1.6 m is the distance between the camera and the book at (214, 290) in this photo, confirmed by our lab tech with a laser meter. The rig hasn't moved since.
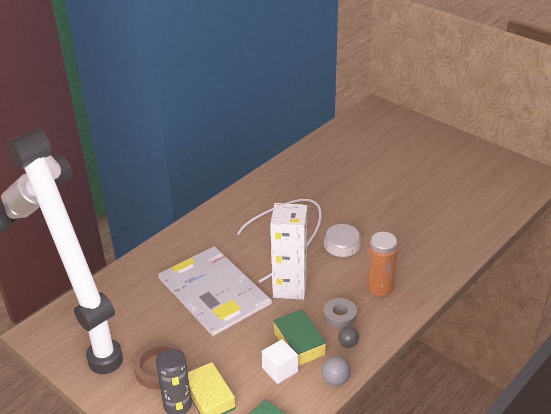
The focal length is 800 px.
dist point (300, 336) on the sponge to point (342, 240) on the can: 0.3 m
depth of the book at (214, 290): 1.6 m
